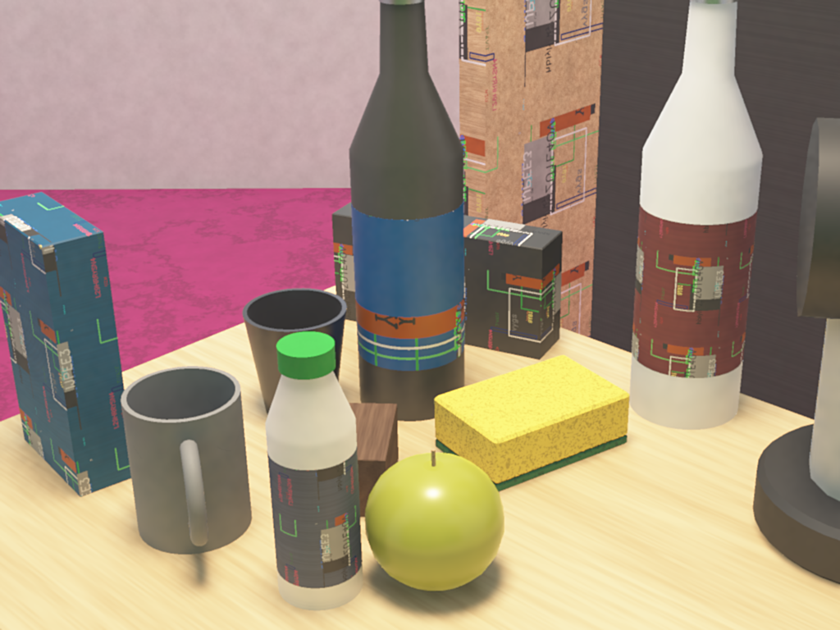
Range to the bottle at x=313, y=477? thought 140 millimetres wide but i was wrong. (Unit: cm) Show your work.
Physical size ≈ 4.7 cm
Opposite edges: (269, 473), (357, 468)
Size in pixels = √((357 − 269)² + (473 − 468)²) = 88 px
Focal length ≈ 1280 px
Distance from the camera = focal length × physical size / size in pixels = 1280 × 4.7 / 88 = 68.4 cm
